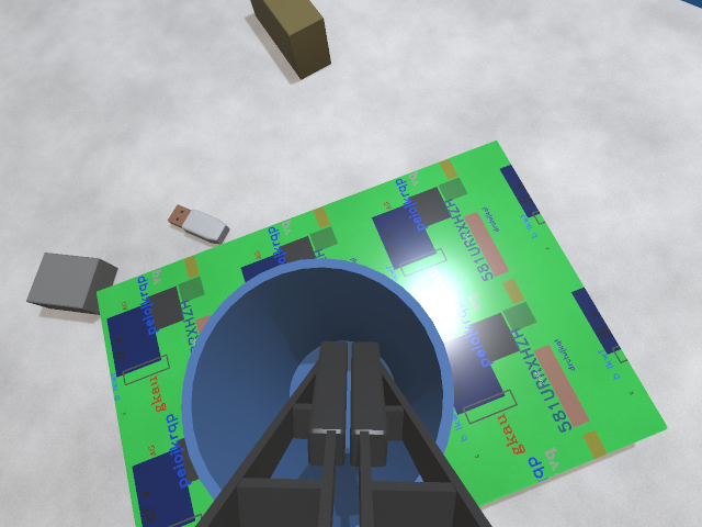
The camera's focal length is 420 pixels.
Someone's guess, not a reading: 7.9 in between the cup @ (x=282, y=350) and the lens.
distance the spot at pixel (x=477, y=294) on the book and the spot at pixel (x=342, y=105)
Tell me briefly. It's about 6.2 in.
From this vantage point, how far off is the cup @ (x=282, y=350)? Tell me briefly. Roughly 6.8 in from the viewpoint.
